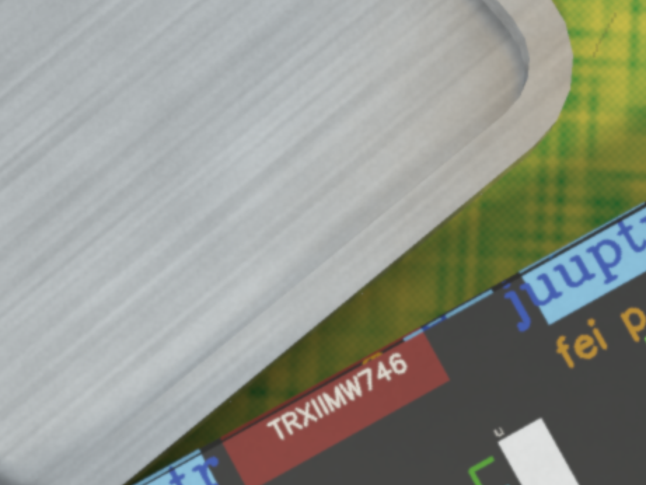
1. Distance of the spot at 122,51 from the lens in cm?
25.6 cm
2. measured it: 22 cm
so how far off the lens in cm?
22 cm
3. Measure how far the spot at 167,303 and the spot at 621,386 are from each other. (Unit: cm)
6.5 cm
